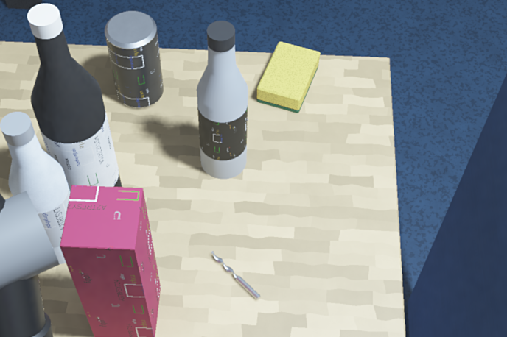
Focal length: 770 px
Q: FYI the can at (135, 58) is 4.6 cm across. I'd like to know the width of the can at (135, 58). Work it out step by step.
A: Physical span ~ 4.6 cm, as given
Answer: 4.6 cm
